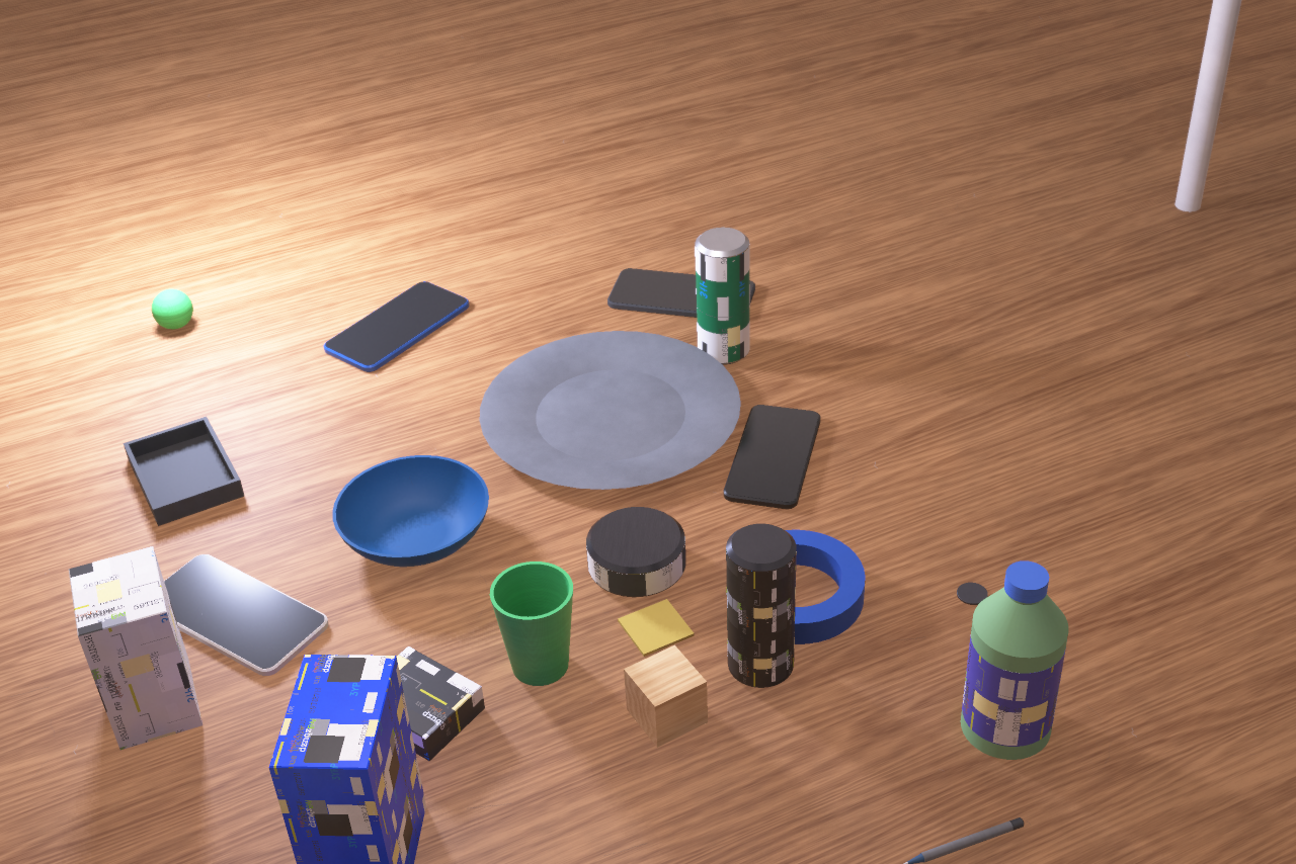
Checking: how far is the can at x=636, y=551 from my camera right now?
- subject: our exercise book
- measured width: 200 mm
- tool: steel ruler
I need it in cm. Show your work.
Actual size: about 8.3 cm
Opposite edges: (586, 551), (684, 551)
Size in pixels = 684 - 586 = 98 px
Focal length: about 1580 px
Distance = focal length * actual size / size in pixels = 1580 * 8.3 / 98 = 133.8 cm
